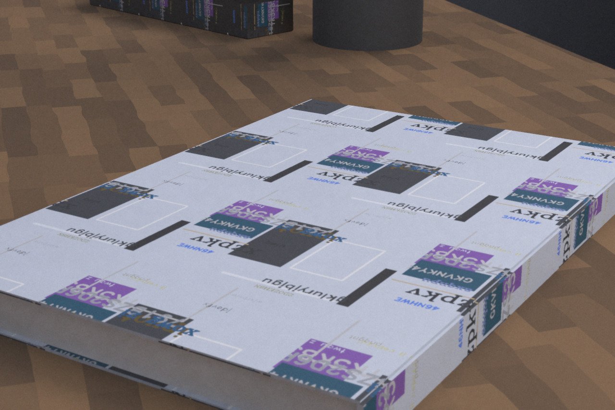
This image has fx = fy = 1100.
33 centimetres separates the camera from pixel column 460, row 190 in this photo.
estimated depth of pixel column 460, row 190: 33 centimetres.
